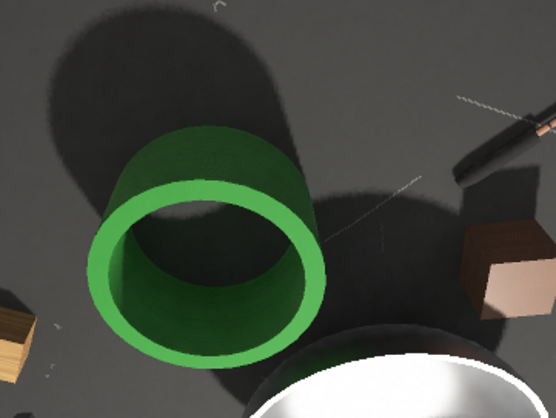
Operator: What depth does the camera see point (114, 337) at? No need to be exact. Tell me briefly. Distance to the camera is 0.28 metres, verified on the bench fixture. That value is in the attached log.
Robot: 0.28 metres, as you mentioned.
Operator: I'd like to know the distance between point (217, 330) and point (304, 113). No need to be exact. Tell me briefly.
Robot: It comes to 0.1 metres.
